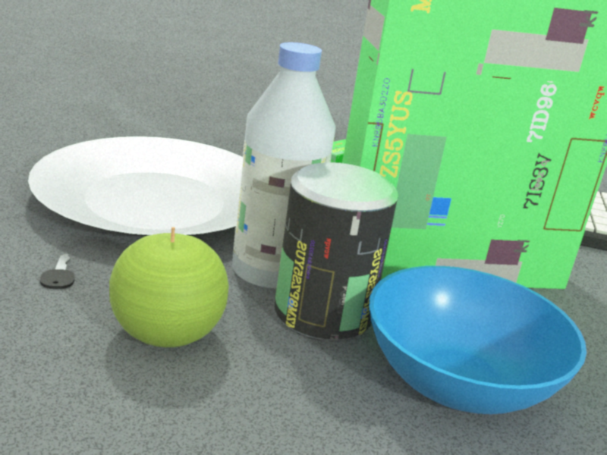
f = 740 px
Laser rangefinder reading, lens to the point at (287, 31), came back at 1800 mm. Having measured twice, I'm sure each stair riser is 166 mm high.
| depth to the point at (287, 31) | 1800 mm |
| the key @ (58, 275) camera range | 685 mm |
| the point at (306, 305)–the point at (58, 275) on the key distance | 234 mm |
